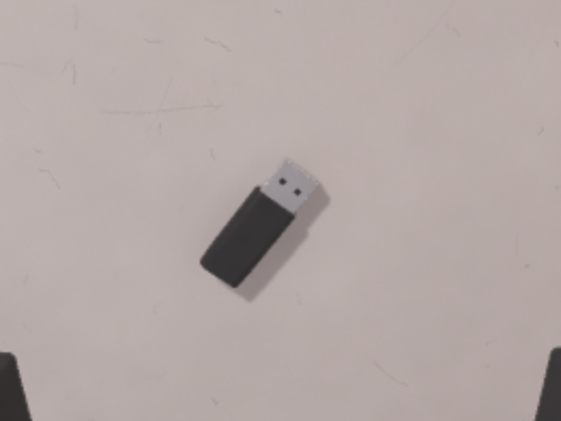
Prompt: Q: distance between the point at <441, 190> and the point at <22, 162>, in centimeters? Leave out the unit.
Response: 12.8

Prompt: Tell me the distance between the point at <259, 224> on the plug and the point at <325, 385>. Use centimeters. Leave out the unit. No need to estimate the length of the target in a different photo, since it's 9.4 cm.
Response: 6.8

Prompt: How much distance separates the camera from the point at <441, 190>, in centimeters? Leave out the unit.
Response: 19.1

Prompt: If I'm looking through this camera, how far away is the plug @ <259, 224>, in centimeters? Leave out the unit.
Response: 18.6

